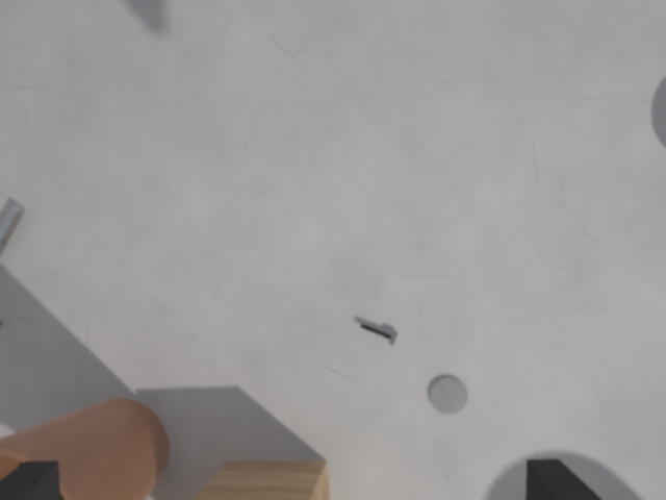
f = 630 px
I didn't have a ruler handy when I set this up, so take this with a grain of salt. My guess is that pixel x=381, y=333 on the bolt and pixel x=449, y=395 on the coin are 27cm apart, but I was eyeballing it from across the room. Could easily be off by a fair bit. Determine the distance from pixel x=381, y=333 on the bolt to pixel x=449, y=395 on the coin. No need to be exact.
about 5cm
